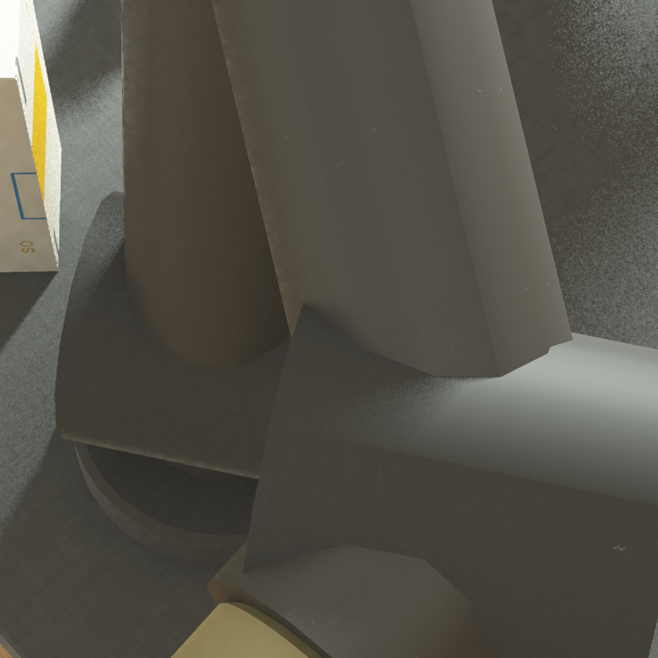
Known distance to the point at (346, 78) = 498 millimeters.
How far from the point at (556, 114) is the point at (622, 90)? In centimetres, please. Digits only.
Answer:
2.5
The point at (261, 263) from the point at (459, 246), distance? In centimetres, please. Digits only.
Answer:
18
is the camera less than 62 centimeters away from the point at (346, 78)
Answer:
Yes.
